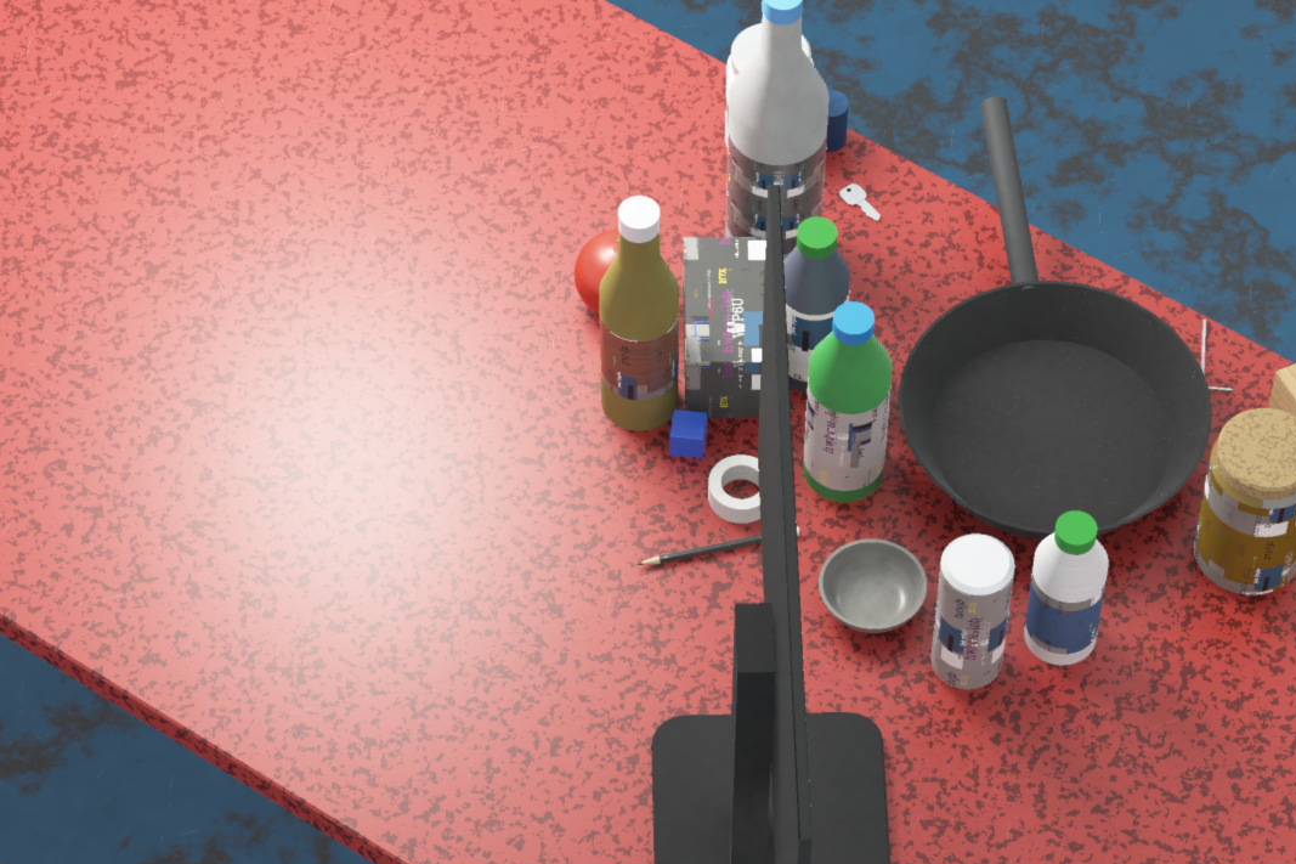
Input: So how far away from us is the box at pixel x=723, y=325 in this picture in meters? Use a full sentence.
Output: Seen from the camera, the box at pixel x=723, y=325 lies at a depth of 3.17 meters.
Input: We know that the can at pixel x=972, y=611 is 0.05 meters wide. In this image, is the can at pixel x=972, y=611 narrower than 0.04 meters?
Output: No
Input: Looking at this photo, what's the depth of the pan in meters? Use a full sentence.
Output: In camera coordinates, the pan has a depth of 3.17 meters.
